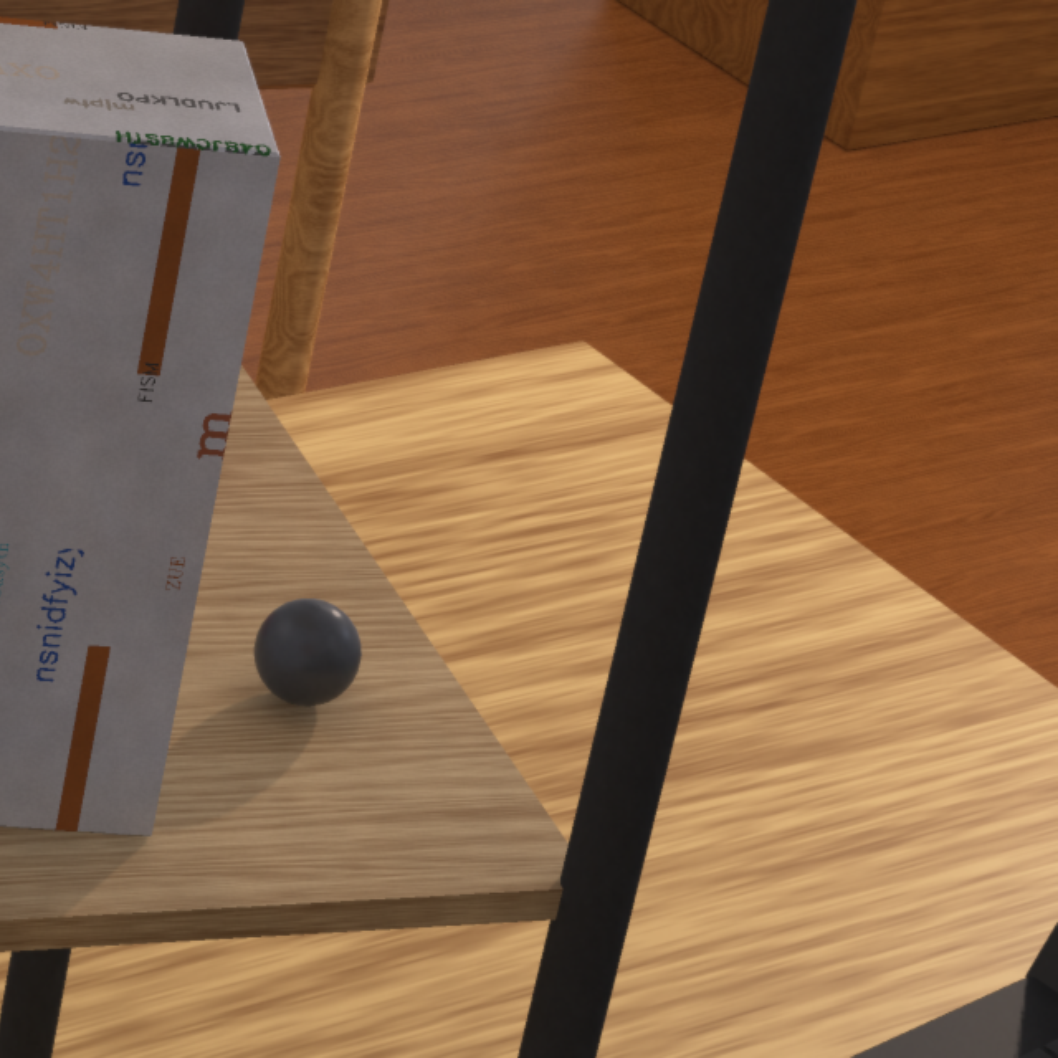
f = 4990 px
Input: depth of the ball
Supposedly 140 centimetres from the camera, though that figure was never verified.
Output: The ball is at a depth of 117.4 centimetres.
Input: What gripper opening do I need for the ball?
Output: The ball measures 2.5 centimetres across.
